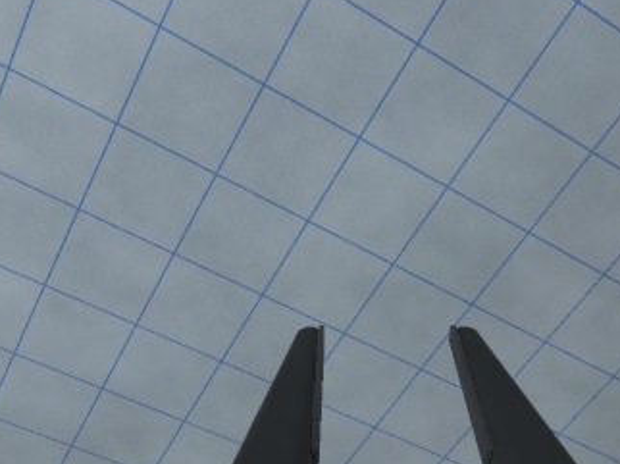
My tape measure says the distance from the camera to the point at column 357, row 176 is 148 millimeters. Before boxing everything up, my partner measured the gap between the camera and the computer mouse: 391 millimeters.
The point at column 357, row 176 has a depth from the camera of 148 millimeters.
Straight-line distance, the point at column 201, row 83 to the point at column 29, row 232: 64 millimeters.
